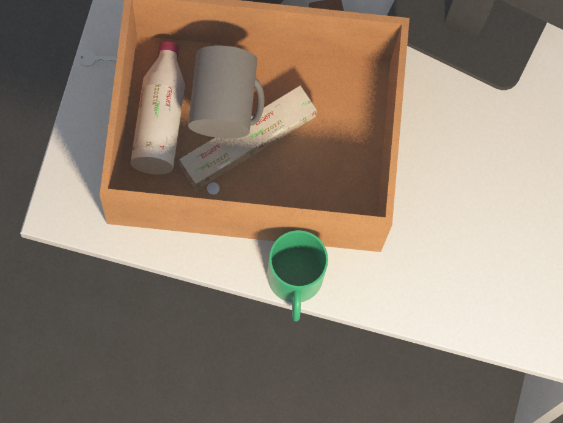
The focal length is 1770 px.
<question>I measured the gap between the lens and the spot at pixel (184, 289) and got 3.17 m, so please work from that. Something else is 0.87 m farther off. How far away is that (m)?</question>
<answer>It works out to 4.04 m.</answer>
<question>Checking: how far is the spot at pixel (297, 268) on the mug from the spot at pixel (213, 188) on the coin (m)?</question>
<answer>0.17 m</answer>
